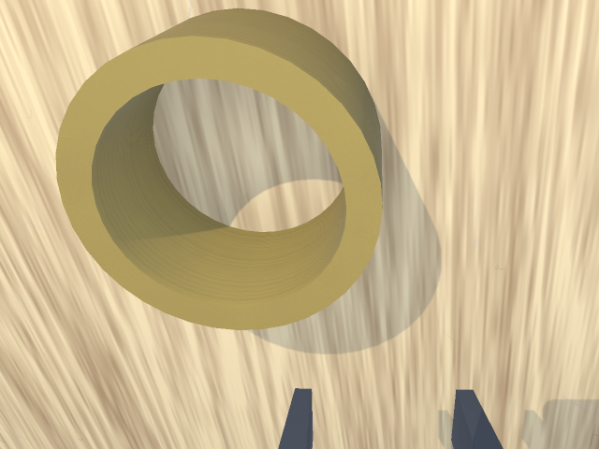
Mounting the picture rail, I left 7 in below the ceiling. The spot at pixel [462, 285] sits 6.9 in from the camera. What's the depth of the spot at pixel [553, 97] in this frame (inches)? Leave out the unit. 5.5
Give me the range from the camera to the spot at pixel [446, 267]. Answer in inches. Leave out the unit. 6.8
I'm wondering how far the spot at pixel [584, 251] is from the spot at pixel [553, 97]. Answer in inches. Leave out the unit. 2.2
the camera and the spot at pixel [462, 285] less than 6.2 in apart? Nope
